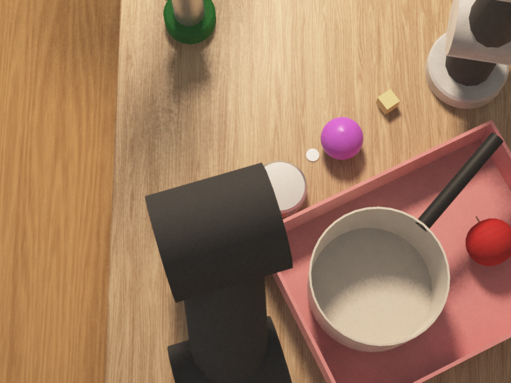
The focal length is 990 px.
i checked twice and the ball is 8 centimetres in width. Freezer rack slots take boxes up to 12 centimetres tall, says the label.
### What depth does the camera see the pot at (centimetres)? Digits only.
185

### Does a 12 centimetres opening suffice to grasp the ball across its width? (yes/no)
Yes

